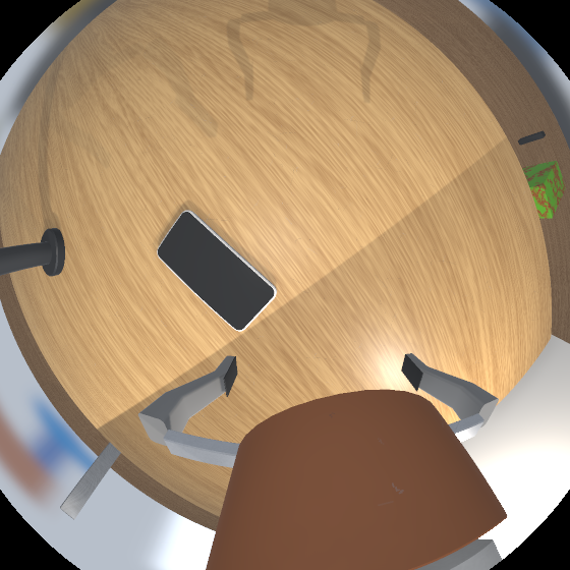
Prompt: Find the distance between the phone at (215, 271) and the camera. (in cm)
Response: Roughly 23.2 centimetres from the viewpoint.

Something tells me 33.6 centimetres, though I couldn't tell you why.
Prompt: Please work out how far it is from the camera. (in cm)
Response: Maybe 23.2 centimetres.

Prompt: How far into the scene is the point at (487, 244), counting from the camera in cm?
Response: 21.6 centimetres.

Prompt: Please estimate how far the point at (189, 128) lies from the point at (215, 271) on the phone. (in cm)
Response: Somewhere around 18.6 centimetres.

